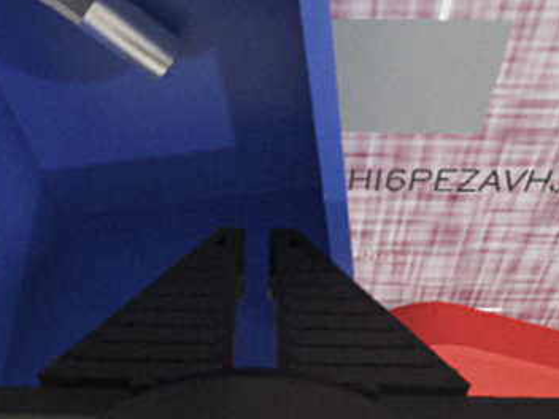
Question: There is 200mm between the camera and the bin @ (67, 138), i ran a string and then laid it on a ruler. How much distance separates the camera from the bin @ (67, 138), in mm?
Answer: You said it's 200 mm.

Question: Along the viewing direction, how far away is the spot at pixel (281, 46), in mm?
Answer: The camera is 178 mm from the spot at pixel (281, 46).

